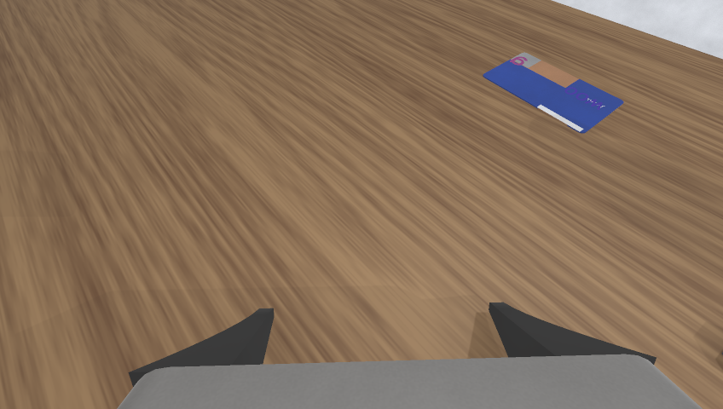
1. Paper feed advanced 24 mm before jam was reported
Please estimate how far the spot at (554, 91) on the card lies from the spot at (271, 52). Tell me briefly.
Just about 231 mm.
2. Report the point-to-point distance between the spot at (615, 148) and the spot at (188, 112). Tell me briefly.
291 mm
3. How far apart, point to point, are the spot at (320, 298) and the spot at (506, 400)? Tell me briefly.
95 mm or so.
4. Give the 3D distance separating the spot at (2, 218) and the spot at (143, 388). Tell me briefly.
Approximately 189 mm.
